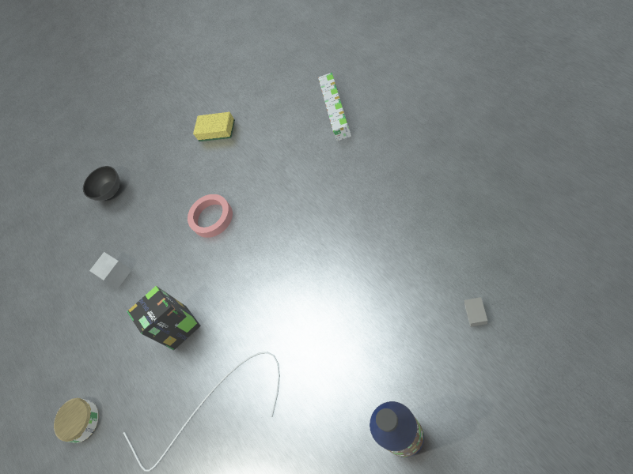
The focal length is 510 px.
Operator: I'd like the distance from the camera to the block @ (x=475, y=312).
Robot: approximately 36.4 inches
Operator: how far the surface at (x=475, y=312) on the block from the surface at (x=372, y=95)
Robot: approximately 23.9 inches
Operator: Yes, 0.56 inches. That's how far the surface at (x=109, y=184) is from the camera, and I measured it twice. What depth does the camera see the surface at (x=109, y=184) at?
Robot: I think there's been a mix-up: it looks like 53.5 inches, not 0.56 inches.
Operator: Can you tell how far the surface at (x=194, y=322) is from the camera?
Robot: approximately 42 inches
